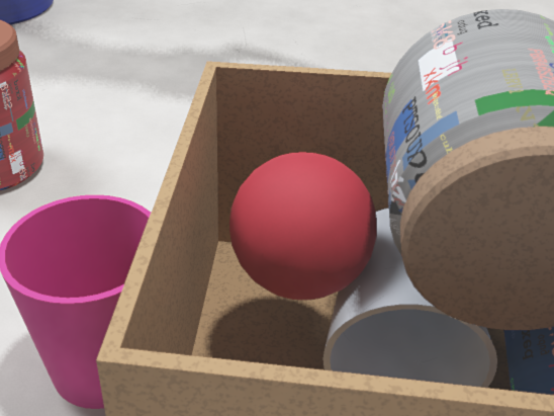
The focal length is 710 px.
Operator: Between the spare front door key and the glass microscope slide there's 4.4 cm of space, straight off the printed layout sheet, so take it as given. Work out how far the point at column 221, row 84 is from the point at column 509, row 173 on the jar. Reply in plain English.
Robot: Straight-line distance, the point at column 509, row 173 on the jar to the point at column 221, row 84: 18.1 cm.
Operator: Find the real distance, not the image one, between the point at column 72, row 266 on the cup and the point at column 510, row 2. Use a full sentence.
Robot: A string stretched from the point at column 72, row 266 on the cup to the point at column 510, row 2 would measure 59 cm.
